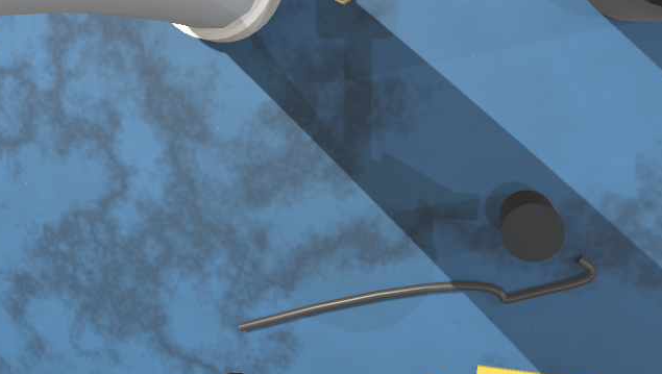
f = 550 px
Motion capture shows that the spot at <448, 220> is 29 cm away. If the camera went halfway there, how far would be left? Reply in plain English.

That comes to 14.5 cm.

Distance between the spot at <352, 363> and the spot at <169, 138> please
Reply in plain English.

I get 17.2 cm.

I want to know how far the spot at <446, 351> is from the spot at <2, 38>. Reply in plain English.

Straight line: 33.3 cm.

